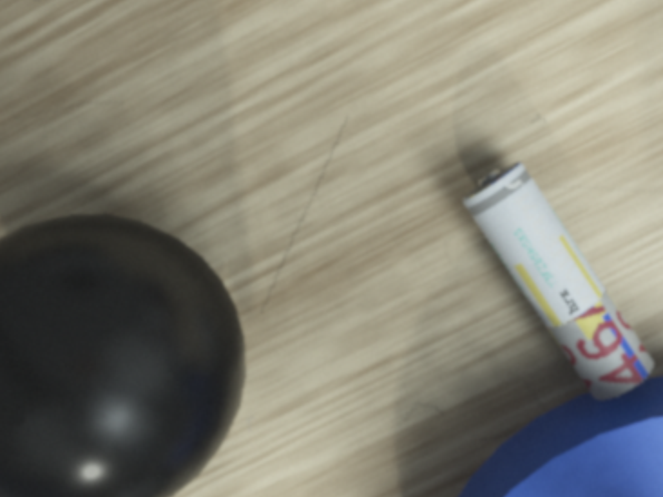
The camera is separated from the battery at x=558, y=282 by 16 centimetres.
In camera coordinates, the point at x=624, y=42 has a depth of 17 centimetres.
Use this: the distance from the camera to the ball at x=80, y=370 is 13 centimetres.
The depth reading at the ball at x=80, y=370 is 13 centimetres.
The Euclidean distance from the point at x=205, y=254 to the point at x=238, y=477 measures 5 centimetres.
